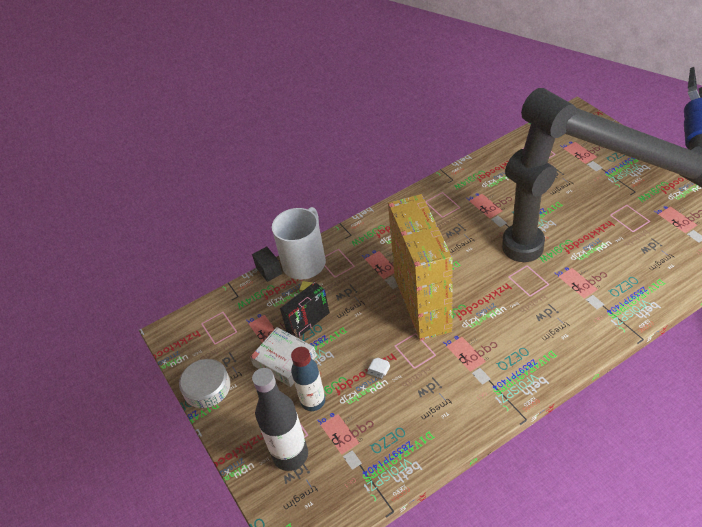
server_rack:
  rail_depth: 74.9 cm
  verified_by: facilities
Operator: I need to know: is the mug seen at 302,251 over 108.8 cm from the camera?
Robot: Yep.
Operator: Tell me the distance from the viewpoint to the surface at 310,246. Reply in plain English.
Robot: The distance from the camera to the surface at 310,246 is 138.9 cm.
